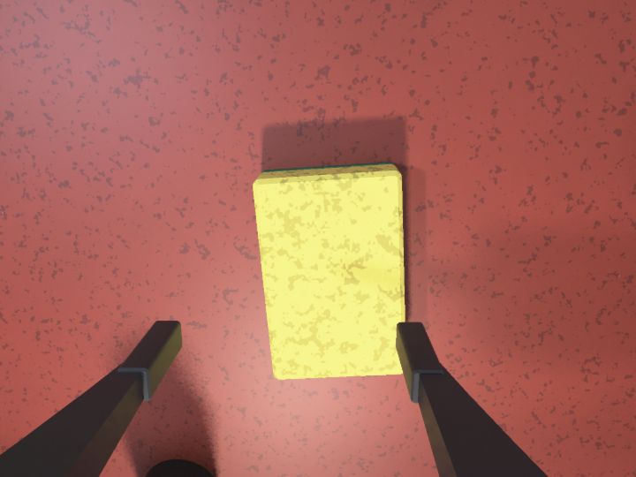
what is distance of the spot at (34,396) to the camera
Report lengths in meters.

0.279

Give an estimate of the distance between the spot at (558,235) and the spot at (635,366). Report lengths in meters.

0.084

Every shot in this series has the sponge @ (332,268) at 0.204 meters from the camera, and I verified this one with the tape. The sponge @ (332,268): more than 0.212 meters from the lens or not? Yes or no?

no

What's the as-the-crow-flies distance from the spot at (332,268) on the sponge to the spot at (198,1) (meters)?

0.117

